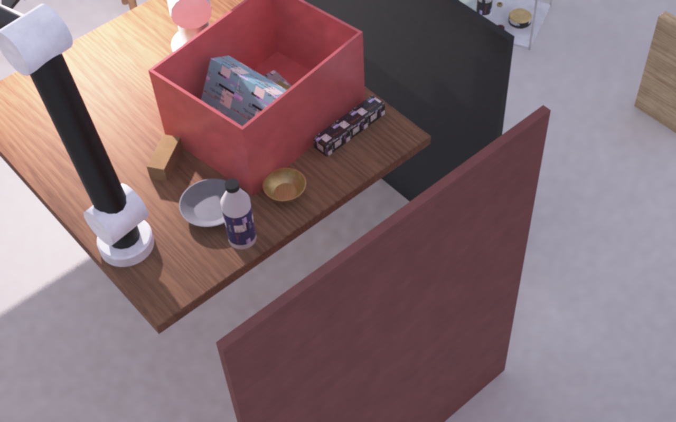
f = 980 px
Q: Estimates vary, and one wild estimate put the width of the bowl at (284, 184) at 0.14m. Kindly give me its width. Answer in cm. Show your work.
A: Depth ≈ 224.8 cm
Edge pixels: (262, 185), (306, 185)
Size in the image = 306 - 262 = 44 px
Actual size = depth * size in the image / focal length = 224.8 * 44 / 980 = 10.1 cm
